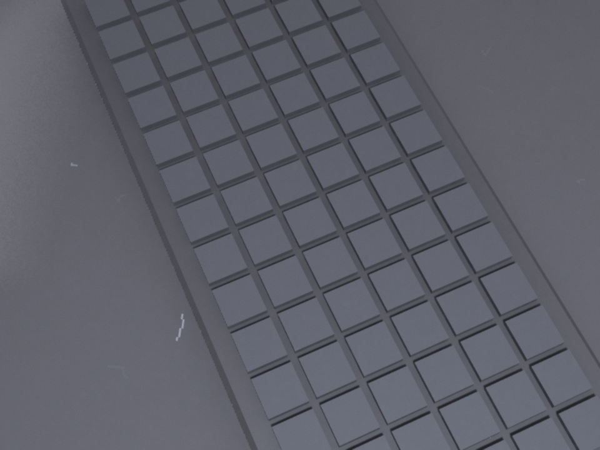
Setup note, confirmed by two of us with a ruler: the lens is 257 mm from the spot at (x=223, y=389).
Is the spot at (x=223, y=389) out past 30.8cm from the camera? no
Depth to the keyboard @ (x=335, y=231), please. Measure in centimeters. about 26.5cm
